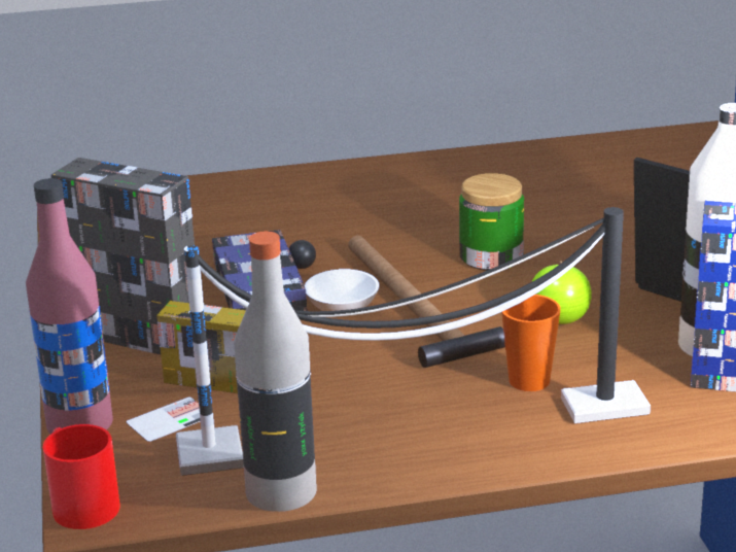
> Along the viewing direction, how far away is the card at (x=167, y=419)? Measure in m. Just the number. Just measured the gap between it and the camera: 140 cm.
1.4
